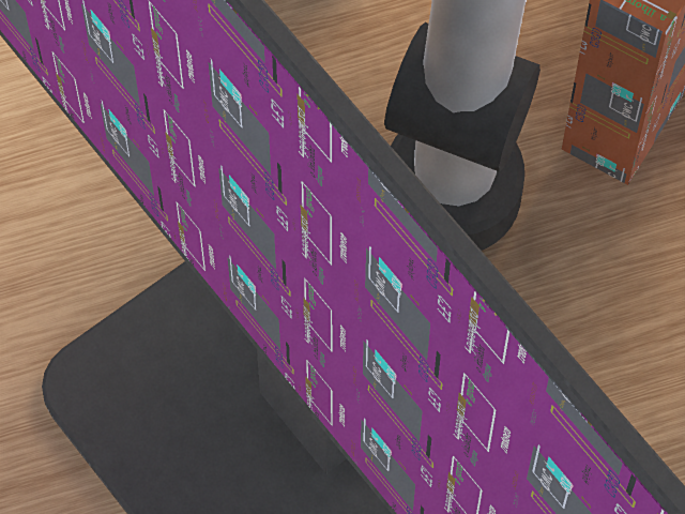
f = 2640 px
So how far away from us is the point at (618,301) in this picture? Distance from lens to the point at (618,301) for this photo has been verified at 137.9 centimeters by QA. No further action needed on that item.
Seen from the camera, the point at (618,301) lies at a depth of 137.9 centimeters.
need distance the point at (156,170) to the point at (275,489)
Measured in 3D, the distance from the point at (156,170) to the point at (275,489) is 21.8 centimeters.
